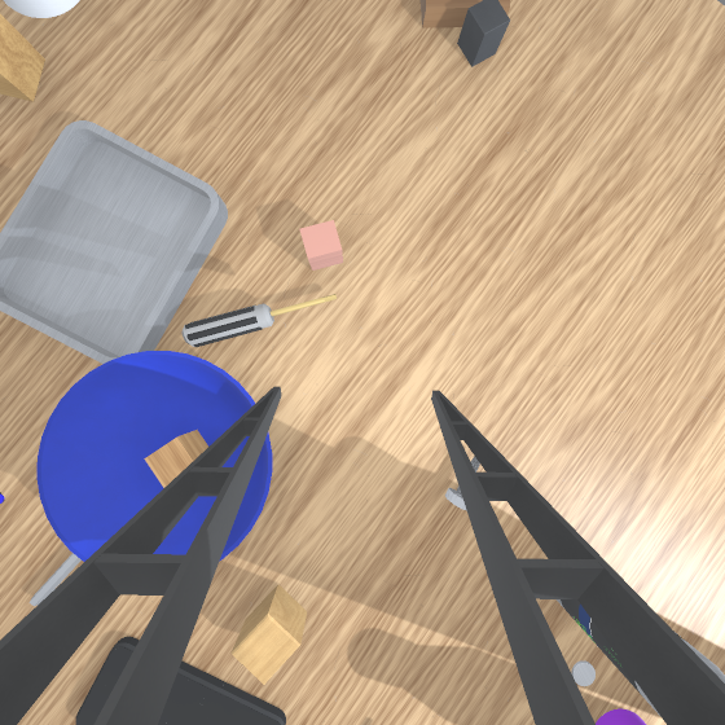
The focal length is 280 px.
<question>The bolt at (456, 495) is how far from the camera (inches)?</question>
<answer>About 8.8 in.</answer>
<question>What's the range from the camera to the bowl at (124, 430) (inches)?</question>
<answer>About 8.9 in.</answer>
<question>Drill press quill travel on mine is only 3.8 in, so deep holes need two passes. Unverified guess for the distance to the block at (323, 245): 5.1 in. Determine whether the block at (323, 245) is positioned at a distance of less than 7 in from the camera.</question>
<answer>No.</answer>
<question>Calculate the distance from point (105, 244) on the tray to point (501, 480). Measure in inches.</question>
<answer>About 12.9 in.</answer>
